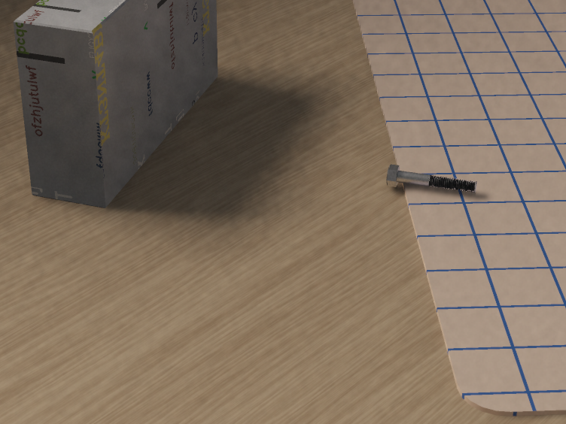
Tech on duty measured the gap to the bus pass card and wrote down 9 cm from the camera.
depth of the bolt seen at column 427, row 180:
64 cm.
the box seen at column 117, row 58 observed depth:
62 cm.
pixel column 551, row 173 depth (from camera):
66 cm.
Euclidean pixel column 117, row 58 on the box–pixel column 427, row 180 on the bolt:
16 cm.
